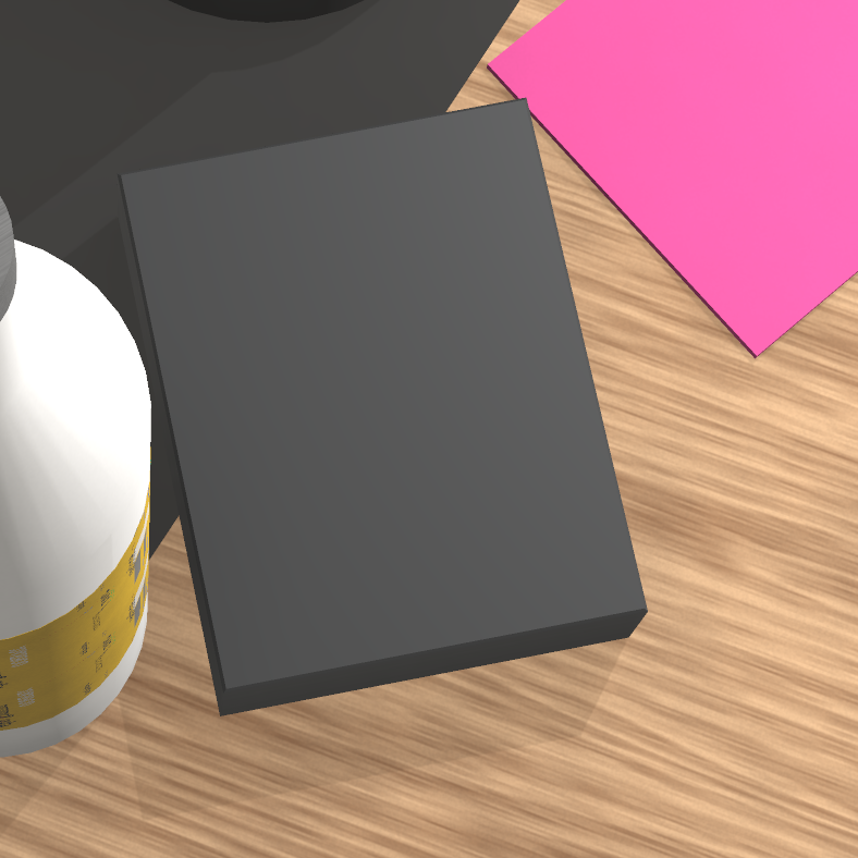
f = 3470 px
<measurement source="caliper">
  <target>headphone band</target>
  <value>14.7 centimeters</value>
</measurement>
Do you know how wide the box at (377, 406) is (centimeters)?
10.4

